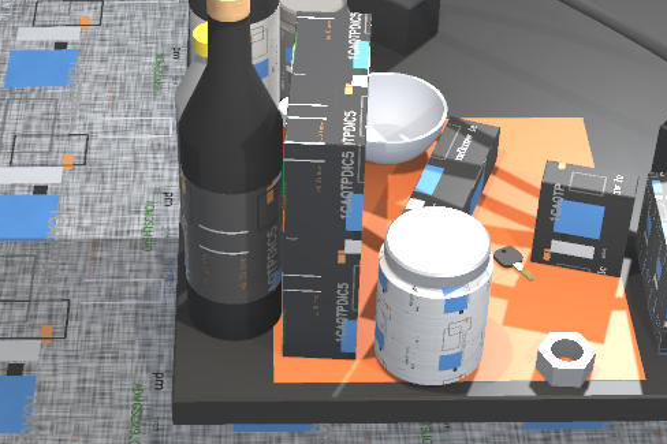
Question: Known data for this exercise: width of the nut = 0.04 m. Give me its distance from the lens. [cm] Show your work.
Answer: True size ≈ 4.0 cm (from the question)
Edges: (536, 359), (593, 359)
Apparent size = 593 - 536 = 57 px
Focal length ≈ 1680 px
Distance = focal length × true size / apparent size = 1680 × 4.0 / 57 = 117.9 cm
